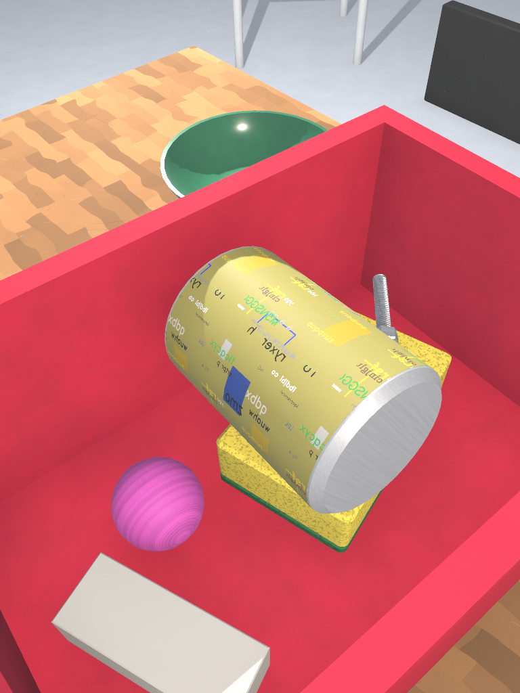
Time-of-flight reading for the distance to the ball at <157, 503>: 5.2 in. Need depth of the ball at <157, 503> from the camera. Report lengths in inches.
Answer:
5.2
